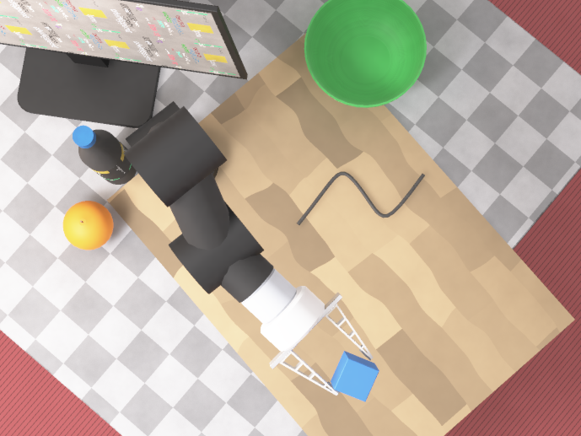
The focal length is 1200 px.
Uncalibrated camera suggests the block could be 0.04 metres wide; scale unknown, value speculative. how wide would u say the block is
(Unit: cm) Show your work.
Depth ≈ 155.5 cm
Edge pixels: (337, 368), (372, 384)
Size in the image = √((372 - 337)² + (384 - 368)²) = 38 px
Physical size = depth × size in the image / focal length = 155.5 × 38 / 1200 = 4.9 cm
